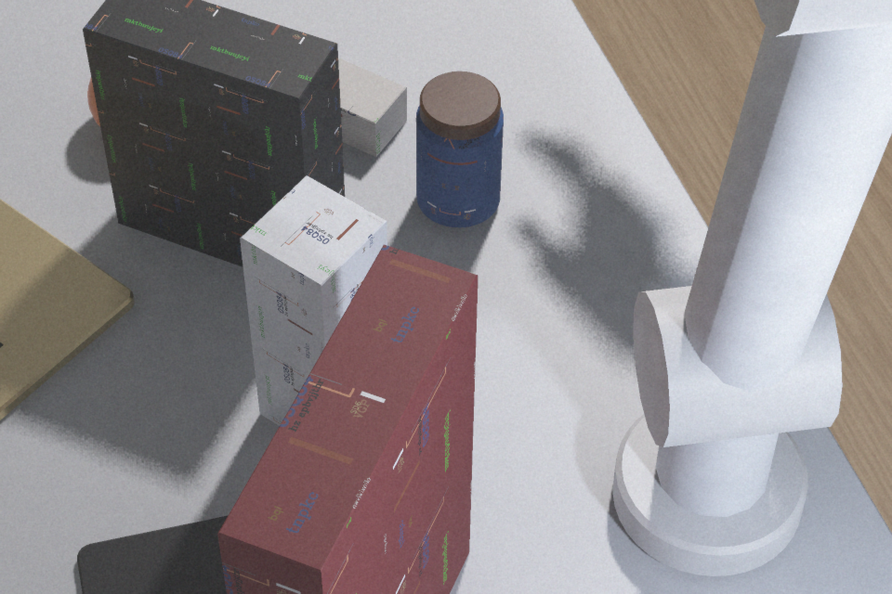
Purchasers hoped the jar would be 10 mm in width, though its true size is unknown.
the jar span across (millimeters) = 64
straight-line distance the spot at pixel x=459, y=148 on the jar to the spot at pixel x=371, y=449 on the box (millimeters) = 459
